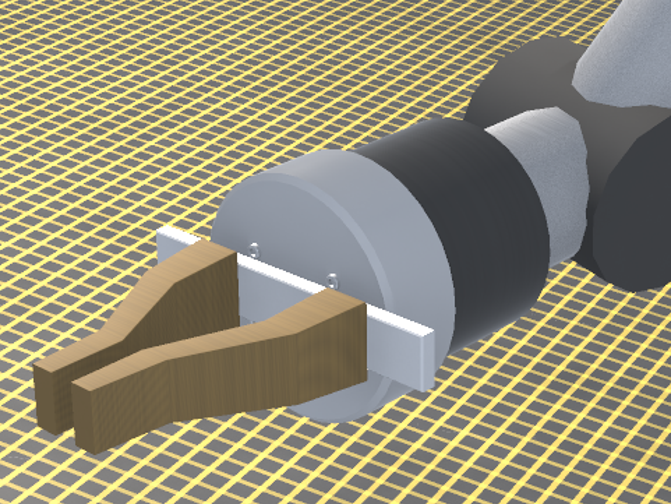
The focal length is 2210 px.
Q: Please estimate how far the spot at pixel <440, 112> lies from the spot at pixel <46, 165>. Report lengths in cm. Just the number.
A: 34.8
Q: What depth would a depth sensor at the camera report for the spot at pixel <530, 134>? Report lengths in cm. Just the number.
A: 74.6
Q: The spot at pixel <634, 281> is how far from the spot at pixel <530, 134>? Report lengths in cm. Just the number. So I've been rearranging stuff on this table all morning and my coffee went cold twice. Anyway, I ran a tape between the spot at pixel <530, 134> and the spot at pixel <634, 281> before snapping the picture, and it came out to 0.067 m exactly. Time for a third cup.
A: 6.7
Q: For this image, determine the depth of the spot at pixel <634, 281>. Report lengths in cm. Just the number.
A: 76.8
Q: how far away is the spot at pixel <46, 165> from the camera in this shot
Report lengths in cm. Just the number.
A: 156.3
